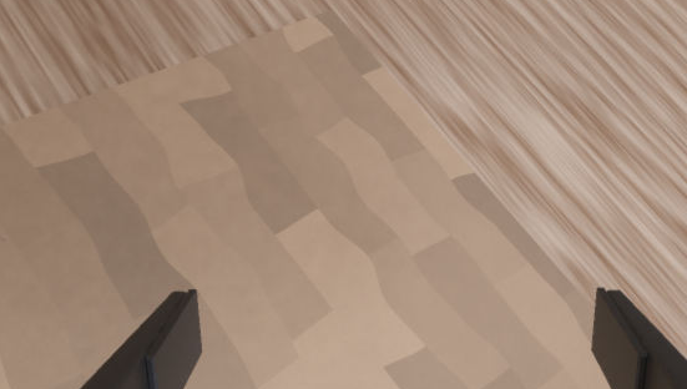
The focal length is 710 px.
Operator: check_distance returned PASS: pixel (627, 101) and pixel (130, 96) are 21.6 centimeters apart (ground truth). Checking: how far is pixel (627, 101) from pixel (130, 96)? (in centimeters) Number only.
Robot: 21.6
